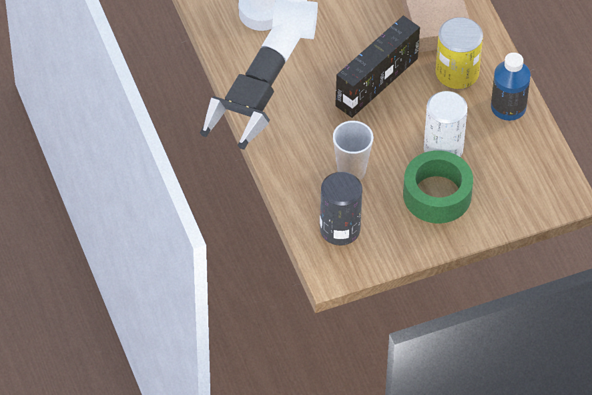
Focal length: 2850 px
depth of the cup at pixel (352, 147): 4.69 m
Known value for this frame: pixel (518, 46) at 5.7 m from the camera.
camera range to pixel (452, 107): 4.62 m
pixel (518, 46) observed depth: 5.7 m
